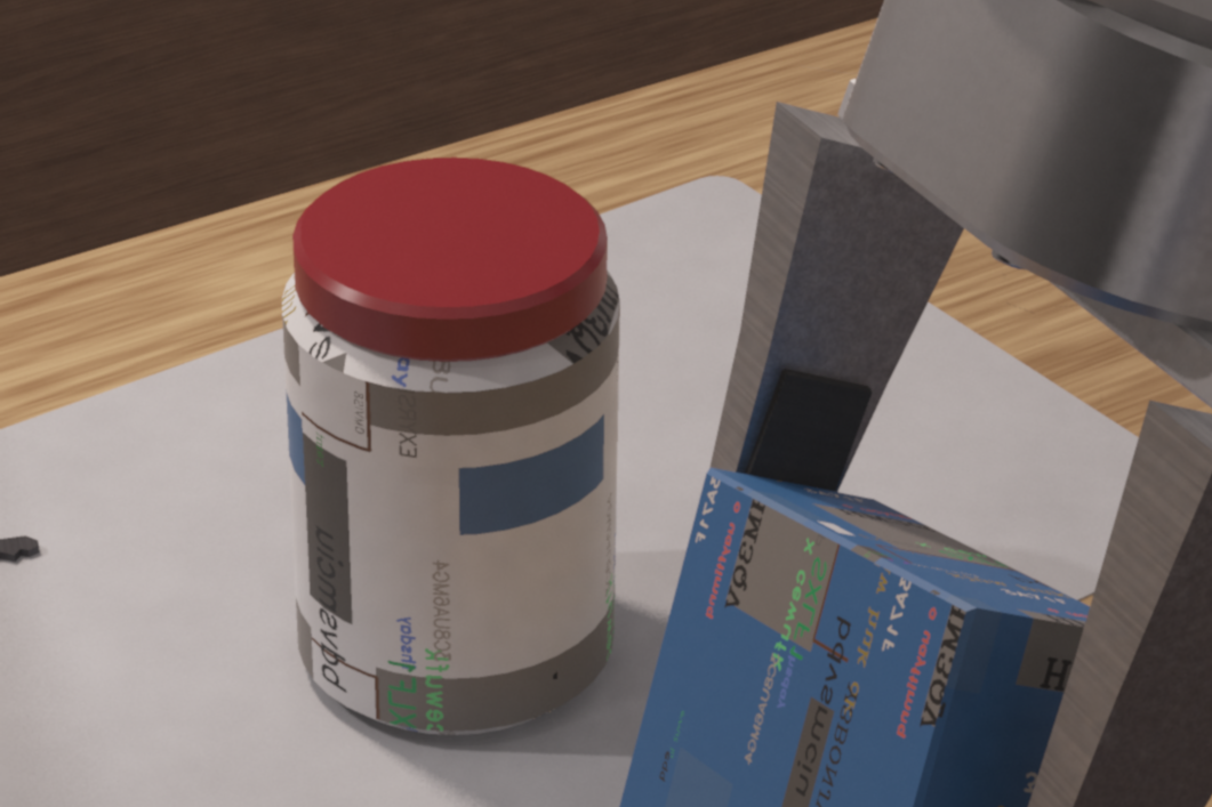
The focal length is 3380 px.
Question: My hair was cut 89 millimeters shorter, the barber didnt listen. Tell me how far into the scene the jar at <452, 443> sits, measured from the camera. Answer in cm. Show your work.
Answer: Physical span ≈ 8.0 cm
Edges: (289, 446), (617, 446)
Apparent span = 617 - 289 = 328 px
Depth = focal length * physical span / apparent span = 3380 * 8.0 / 328 = 82.4 cm
